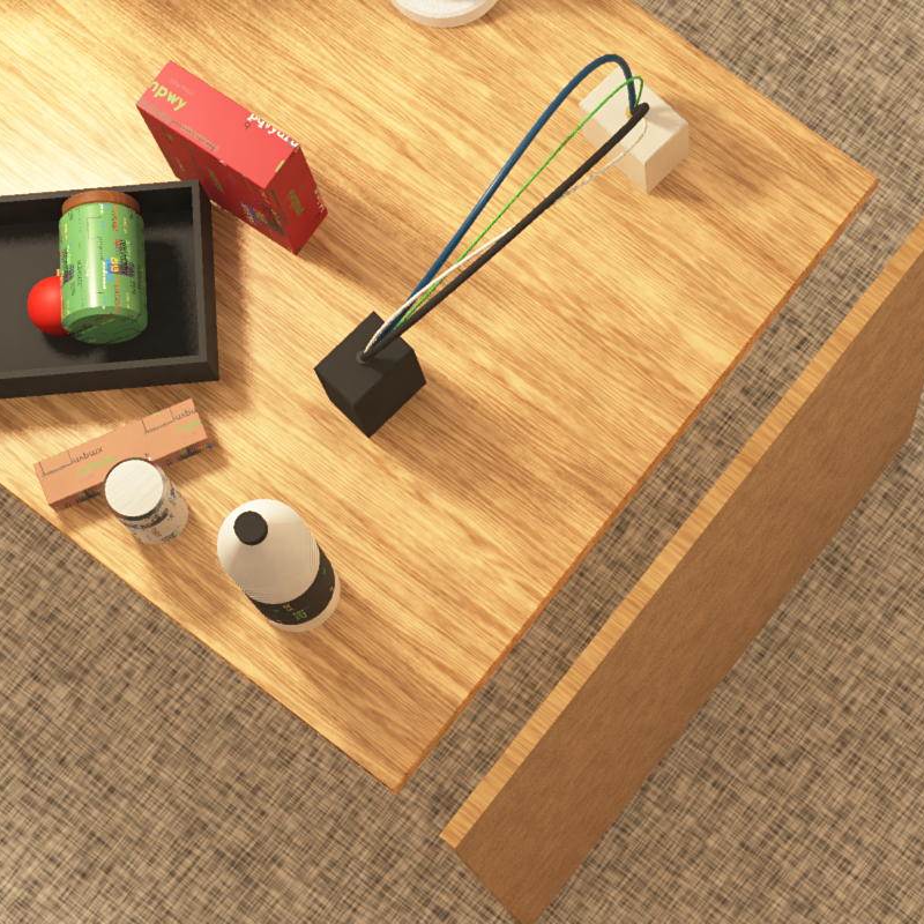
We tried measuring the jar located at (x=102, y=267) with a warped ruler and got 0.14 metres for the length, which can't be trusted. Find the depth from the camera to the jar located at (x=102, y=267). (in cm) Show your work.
True span ≈ 15.9 cm
Edges: (100, 189), (105, 343)
Span in the image = √((105 − 100)² + (343 − 189)²) = 154 px
Focal length ≈ 2810 px
Depth = focal length × true span / span in the image = 2810 × 15.9 / 154 = 290.1 cm
